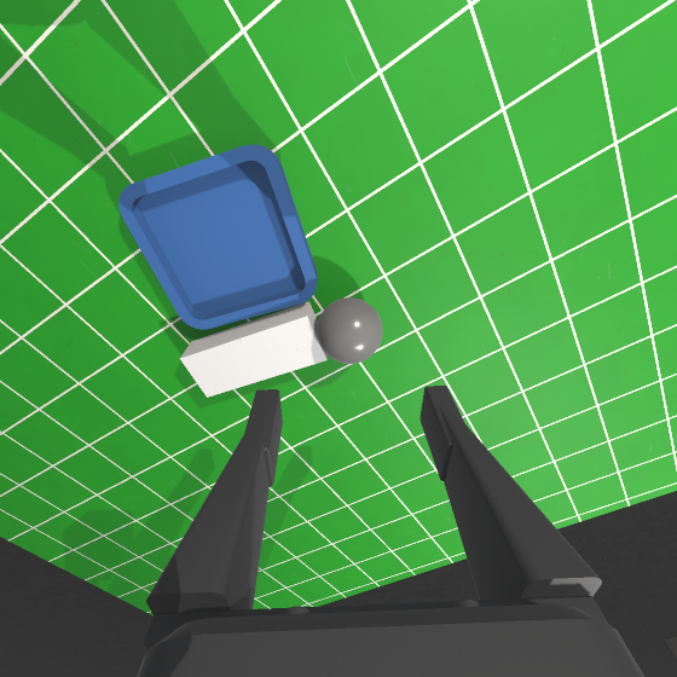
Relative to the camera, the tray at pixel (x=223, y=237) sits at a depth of 0.215 m.
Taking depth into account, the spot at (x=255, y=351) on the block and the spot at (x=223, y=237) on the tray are 0.074 m apart.
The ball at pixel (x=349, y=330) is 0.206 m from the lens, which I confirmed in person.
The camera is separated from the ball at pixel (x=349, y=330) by 0.206 m.
